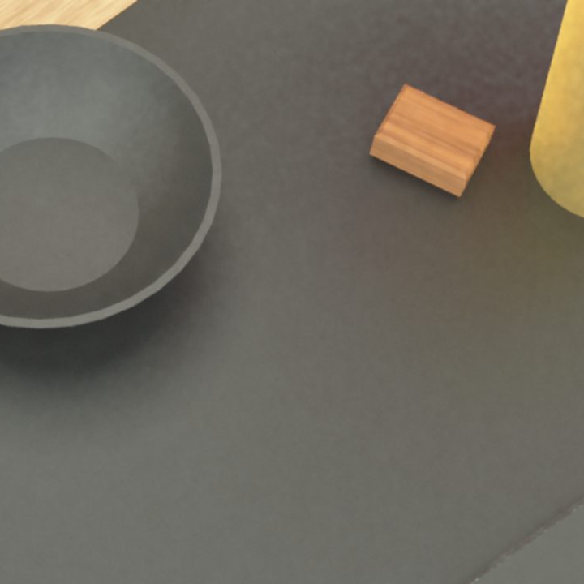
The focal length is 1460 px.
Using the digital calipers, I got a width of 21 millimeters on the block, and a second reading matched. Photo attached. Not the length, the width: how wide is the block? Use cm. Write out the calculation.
True size ≈ 2.1 cm (from the question)
Answer: 2.1 cm
